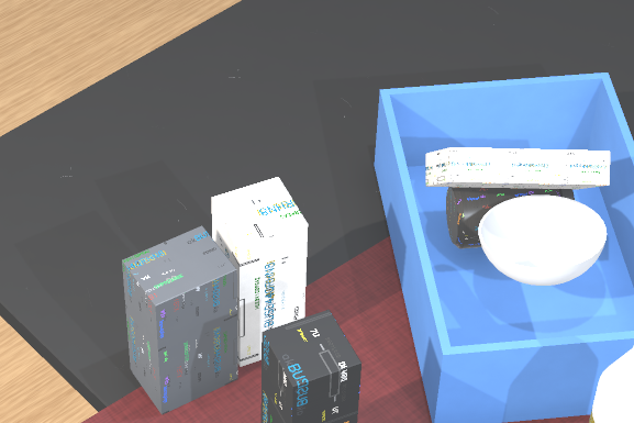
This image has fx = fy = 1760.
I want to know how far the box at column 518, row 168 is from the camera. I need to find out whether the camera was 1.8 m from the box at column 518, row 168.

1.82 m

